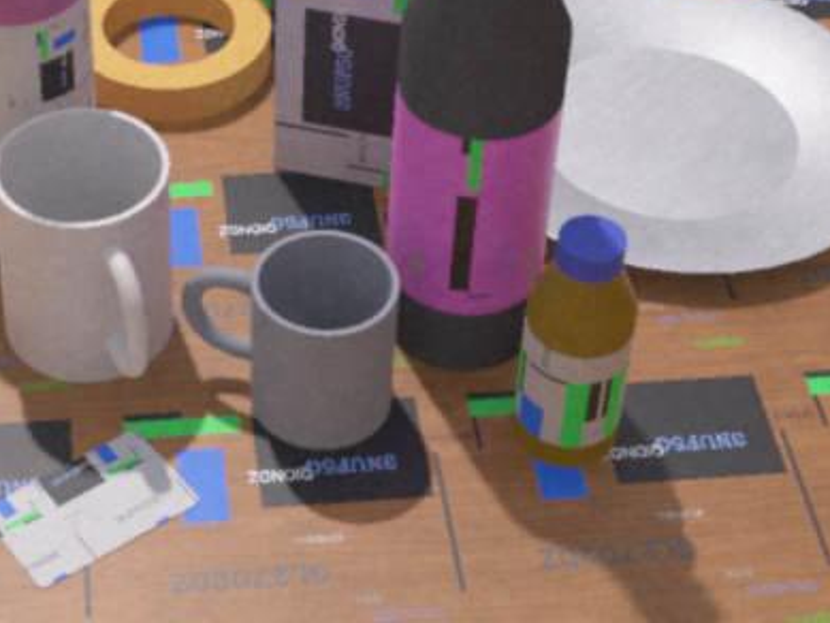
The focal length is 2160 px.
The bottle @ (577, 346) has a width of 47 millimeters.
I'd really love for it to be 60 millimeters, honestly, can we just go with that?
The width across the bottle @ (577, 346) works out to 47 millimeters.
